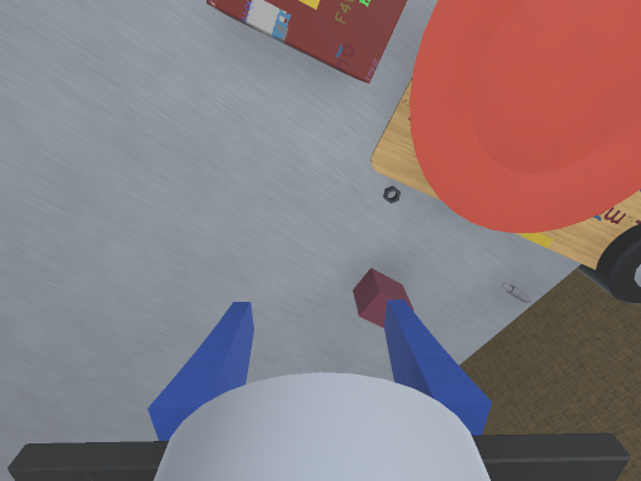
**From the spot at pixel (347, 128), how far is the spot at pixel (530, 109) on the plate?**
145 millimeters

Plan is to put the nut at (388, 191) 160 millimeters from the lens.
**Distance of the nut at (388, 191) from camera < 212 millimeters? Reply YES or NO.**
NO

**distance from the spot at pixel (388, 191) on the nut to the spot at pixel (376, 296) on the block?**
94 millimeters

